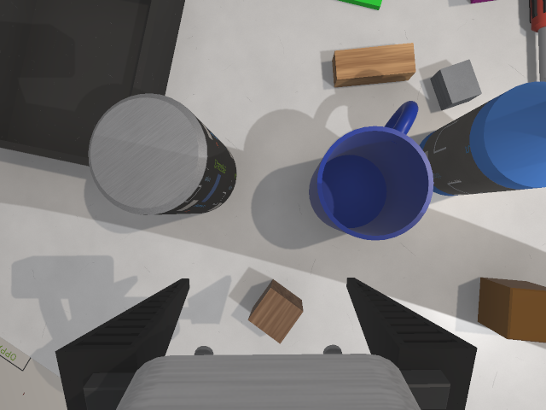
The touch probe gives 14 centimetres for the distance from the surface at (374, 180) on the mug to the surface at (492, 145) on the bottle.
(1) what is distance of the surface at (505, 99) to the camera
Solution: The surface at (505, 99) sits 22.9 centimetres from the camera.
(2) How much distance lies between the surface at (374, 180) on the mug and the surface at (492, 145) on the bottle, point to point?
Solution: The distance from the surface at (374, 180) on the mug to the surface at (492, 145) on the bottle is 14 centimetres.
